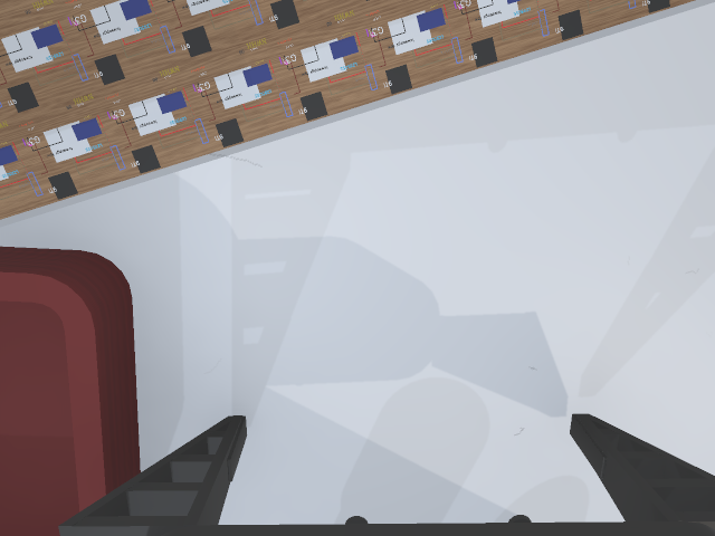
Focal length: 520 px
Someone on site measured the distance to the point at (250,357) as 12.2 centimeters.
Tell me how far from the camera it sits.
12.2 centimeters
